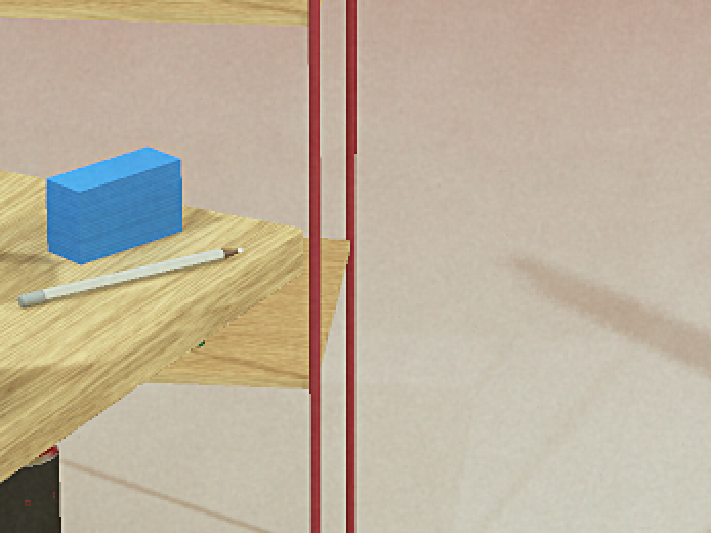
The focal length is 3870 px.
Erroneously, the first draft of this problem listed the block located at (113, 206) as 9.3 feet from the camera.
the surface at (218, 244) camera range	7.3 feet
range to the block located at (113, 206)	7.2 feet
